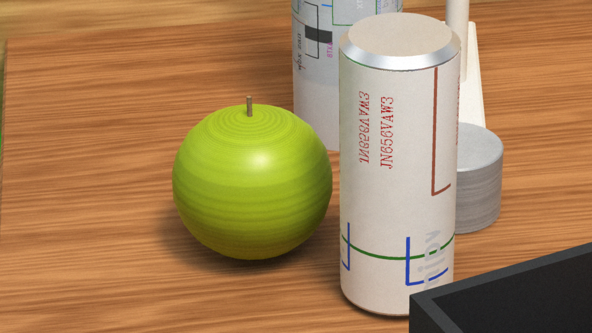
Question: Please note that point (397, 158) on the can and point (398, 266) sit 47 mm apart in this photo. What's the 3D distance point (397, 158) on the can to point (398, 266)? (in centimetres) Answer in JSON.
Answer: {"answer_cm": 4.7}

